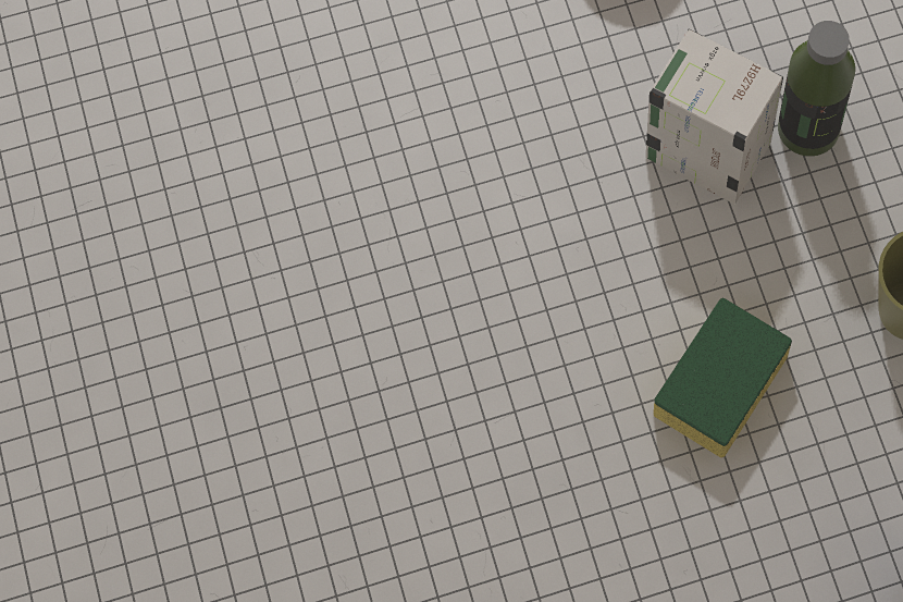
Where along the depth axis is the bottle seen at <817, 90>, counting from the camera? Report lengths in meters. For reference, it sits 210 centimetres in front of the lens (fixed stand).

2.1 metres

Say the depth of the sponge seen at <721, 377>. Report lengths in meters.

2.09 metres

